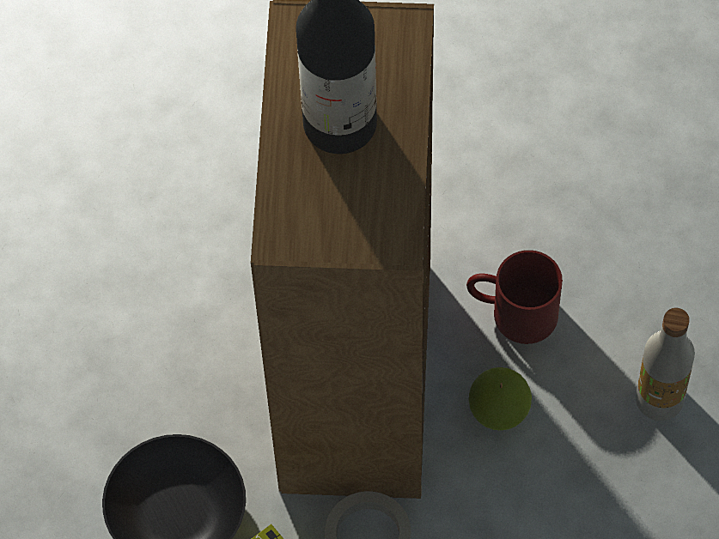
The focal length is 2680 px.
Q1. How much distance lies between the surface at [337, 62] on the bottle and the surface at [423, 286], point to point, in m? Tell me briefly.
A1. Estimated: 0.5 m.

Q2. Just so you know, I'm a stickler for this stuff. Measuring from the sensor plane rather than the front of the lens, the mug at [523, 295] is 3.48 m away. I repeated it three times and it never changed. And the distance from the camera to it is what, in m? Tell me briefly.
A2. Depth: 3.48 m.

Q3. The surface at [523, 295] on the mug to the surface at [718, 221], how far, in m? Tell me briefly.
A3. I get 0.28 m.

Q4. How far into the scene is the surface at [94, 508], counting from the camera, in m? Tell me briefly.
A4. The depth is 3.37 m.

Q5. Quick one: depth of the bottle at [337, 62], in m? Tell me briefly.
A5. Depth: 2.67 m.

